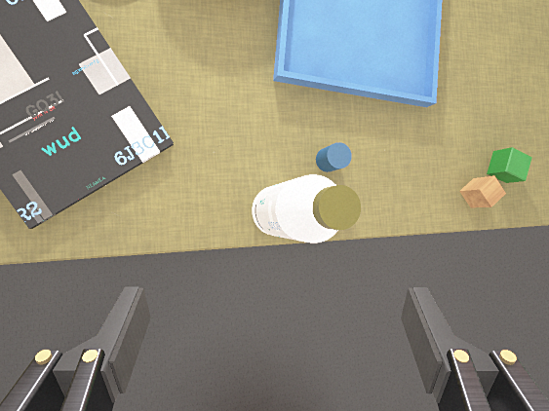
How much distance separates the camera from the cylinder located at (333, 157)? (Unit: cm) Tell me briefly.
Estimated at 40.8 centimetres.

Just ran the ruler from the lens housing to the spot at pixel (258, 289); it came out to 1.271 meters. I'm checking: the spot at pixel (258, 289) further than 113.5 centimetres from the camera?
yes

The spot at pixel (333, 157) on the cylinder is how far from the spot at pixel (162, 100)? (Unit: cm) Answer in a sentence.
It comes to 18.4 centimetres.

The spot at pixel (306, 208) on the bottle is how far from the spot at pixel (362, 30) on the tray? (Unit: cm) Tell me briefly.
Straight line: 27.8 centimetres.

